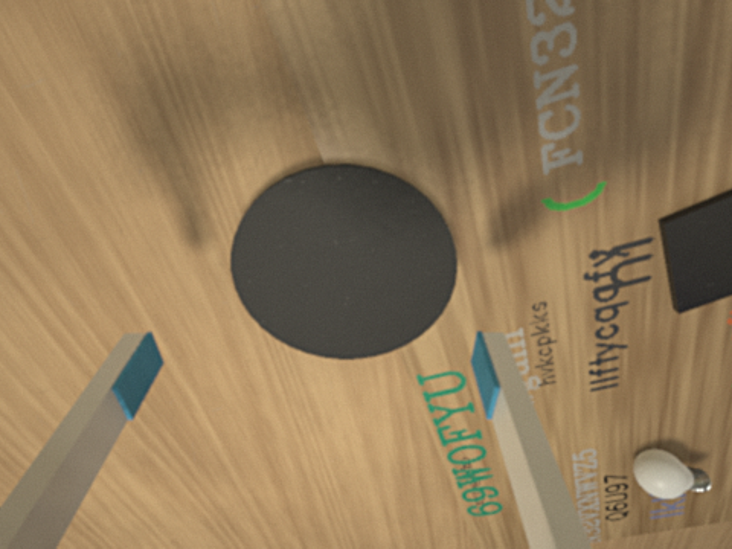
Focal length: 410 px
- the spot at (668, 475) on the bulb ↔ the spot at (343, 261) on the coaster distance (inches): 8
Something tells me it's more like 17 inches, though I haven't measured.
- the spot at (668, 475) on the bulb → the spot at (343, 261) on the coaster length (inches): 8
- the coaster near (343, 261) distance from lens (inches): 6
